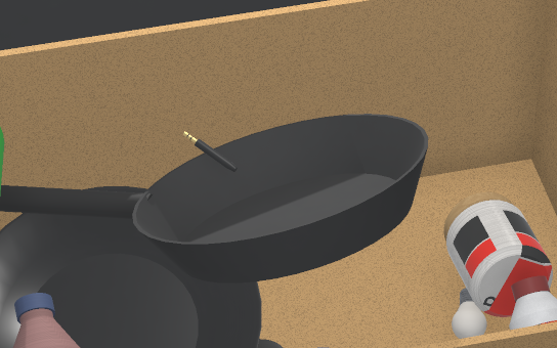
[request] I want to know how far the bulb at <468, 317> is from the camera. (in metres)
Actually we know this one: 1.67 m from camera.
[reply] 1.67 m
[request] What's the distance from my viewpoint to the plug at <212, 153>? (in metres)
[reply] roughly 1.64 m
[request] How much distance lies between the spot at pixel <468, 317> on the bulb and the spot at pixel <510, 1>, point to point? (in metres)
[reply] roughly 0.22 m
